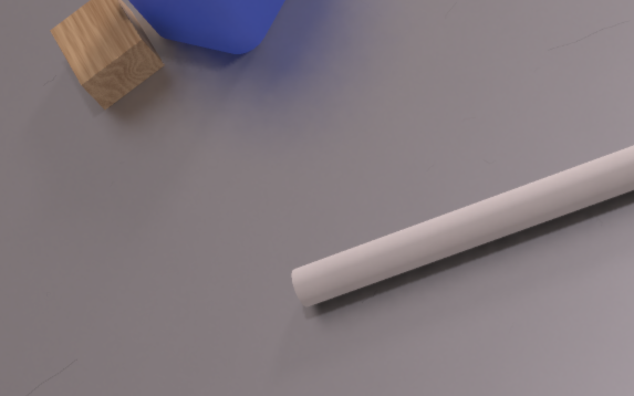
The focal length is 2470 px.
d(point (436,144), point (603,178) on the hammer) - 0.14 metres
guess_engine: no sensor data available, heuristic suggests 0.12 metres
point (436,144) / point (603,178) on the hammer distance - 0.14 metres
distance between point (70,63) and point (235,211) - 0.18 metres
